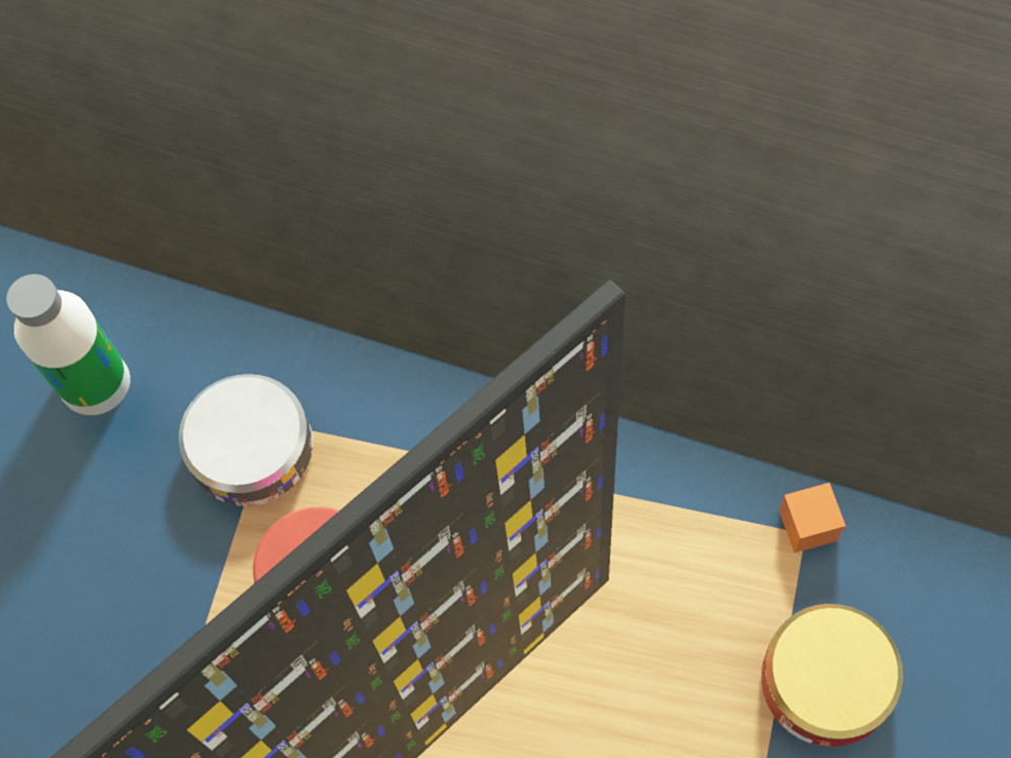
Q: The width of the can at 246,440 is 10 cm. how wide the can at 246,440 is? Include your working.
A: Physical size = 10.0 cm (given)
Answer: 10.0 cm
